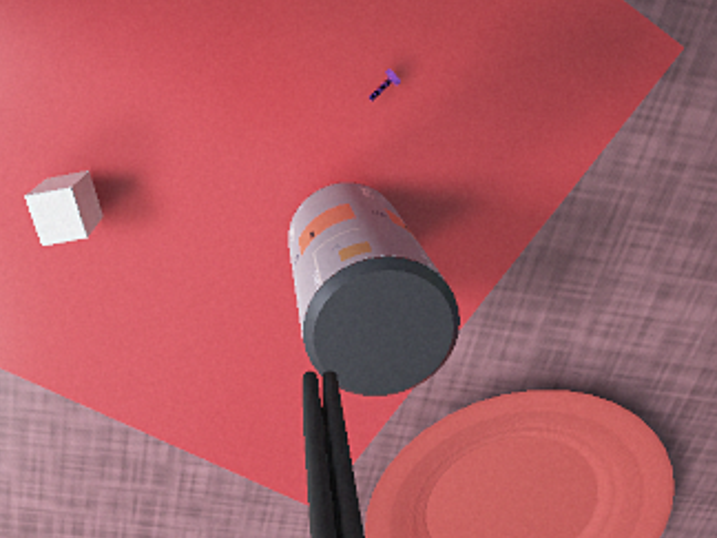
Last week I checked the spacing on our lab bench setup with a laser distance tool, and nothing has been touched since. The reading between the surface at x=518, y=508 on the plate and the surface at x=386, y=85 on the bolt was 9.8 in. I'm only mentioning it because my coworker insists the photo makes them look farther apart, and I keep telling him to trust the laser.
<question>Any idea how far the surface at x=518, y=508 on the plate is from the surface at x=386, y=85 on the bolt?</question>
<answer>9.8 in</answer>
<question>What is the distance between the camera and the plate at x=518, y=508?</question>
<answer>Around 14.3 in</answer>
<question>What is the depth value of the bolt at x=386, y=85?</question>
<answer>Around 10 in</answer>
